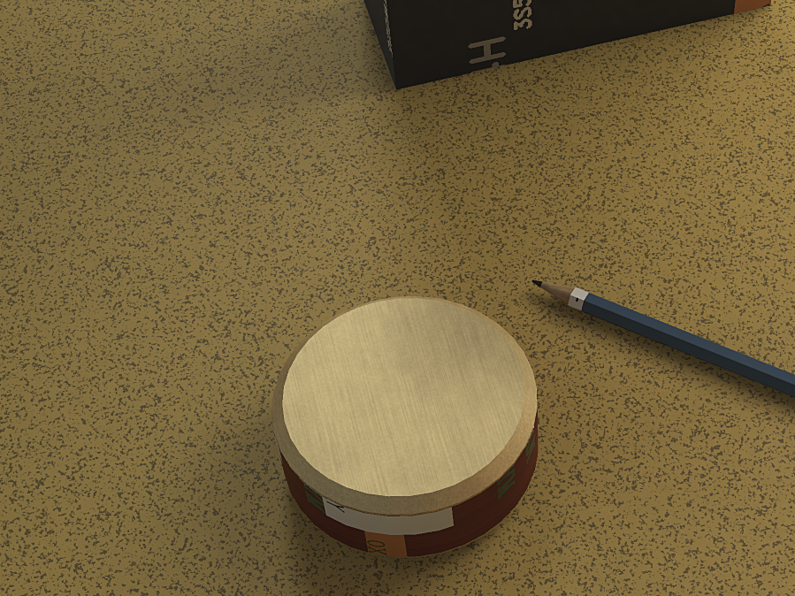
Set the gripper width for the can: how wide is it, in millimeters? roughly 83 mm
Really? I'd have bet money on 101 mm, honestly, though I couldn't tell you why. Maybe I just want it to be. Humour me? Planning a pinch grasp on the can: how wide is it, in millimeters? I'd say 83 mm.
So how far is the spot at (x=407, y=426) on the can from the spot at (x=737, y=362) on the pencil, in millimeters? 121 mm or so.
